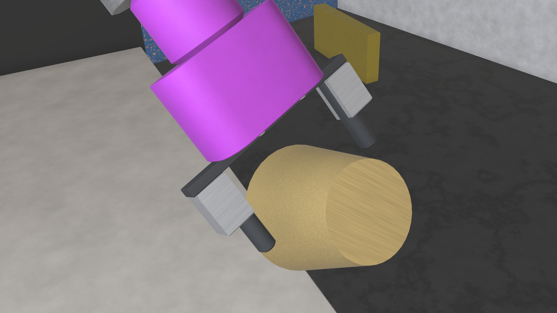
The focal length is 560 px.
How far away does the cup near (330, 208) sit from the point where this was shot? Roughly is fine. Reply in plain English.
The cup near (330, 208) sits 31 cm from the camera.
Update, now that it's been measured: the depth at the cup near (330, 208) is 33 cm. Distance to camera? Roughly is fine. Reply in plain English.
Seen from the camera, the cup near (330, 208) lies at a depth of 33 cm.
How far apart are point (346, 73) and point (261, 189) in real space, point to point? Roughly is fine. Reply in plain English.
Measured in 3D, the distance from point (346, 73) to point (261, 189) is 10 cm.
